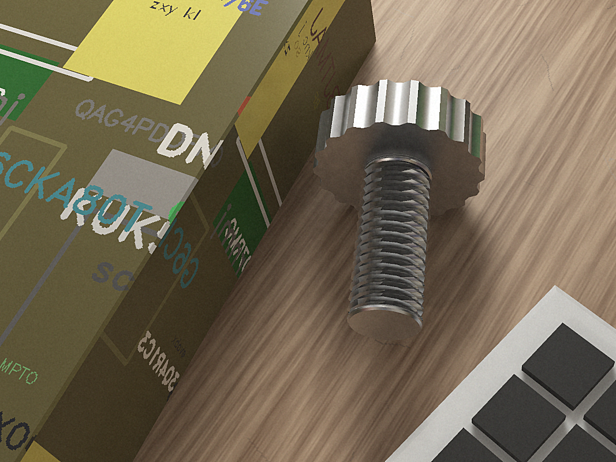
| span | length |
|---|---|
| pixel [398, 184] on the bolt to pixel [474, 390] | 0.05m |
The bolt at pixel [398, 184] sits 0.22m from the camera.
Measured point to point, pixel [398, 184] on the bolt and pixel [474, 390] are 0.05m apart.
